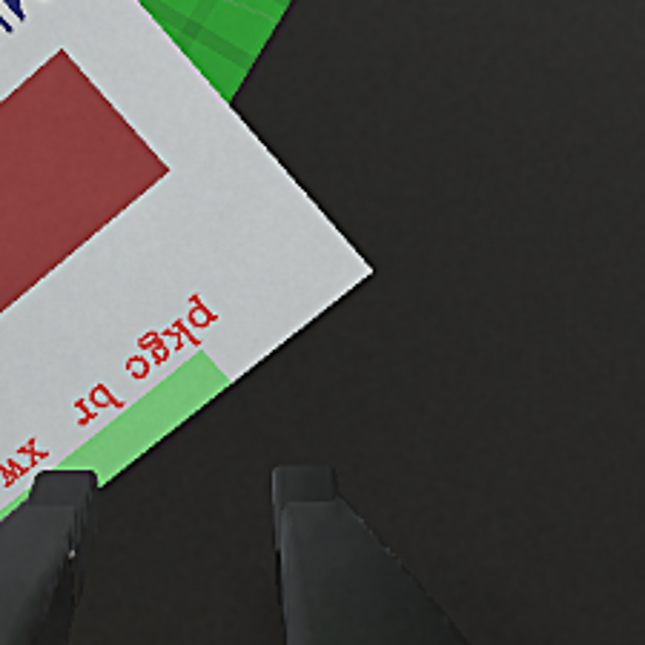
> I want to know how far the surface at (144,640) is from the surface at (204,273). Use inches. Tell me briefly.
Roughly 2.6 in.
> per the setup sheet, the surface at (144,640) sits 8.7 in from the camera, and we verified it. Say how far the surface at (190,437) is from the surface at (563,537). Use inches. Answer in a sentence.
It comes to 2.5 in.
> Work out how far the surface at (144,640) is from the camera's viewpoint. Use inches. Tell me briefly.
From what you told me, 8.7 in.
